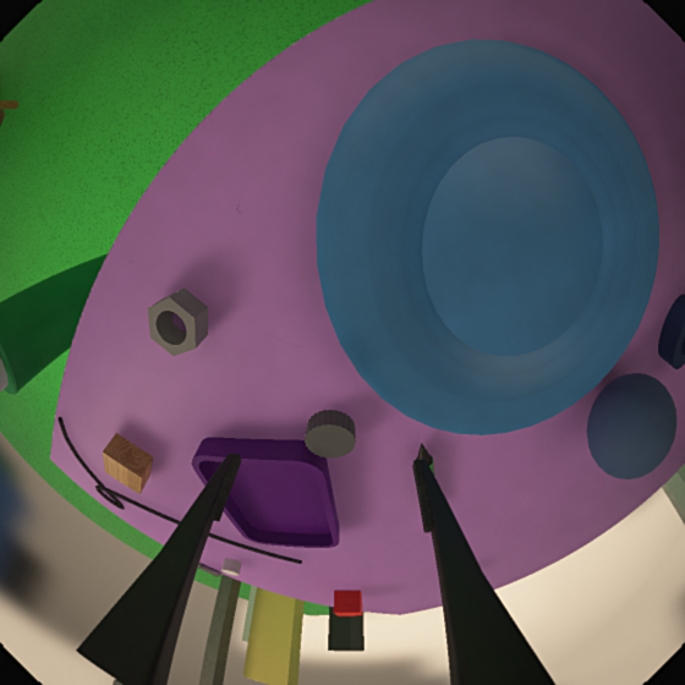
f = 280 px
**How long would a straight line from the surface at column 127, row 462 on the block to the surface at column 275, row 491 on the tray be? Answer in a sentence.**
As the crow flies, the surface at column 127, row 462 on the block to the surface at column 275, row 491 on the tray is 0.118 m.

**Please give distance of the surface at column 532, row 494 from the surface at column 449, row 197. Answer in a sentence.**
Measured point to point, the surface at column 532, row 494 and the surface at column 449, row 197 are 0.268 m apart.

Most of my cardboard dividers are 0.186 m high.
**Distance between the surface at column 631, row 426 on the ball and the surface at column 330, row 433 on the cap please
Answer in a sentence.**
The segment joining the surface at column 631, row 426 on the ball and the surface at column 330, row 433 on the cap has a length of 0.175 m.

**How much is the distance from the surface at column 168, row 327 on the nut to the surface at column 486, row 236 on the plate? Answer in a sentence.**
The segment joining the surface at column 168, row 327 on the nut and the surface at column 486, row 236 on the plate has a length of 0.147 m.

